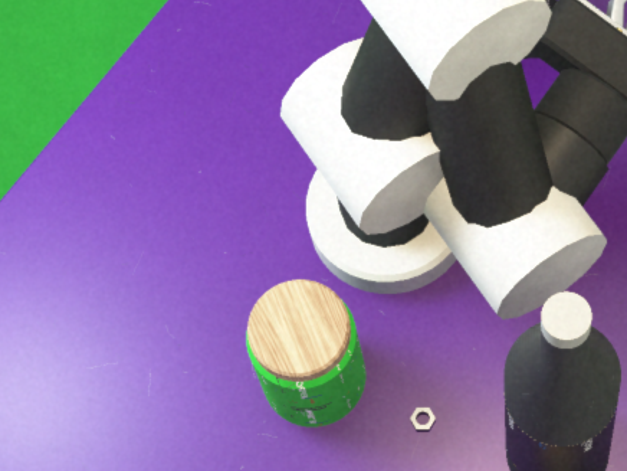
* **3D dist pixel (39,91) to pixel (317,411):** 1 meter
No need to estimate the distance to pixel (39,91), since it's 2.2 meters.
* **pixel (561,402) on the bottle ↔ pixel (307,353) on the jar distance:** 0.19 meters
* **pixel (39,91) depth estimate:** 2.2 meters
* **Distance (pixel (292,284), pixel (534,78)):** 0.28 meters
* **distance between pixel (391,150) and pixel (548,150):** 0.11 meters
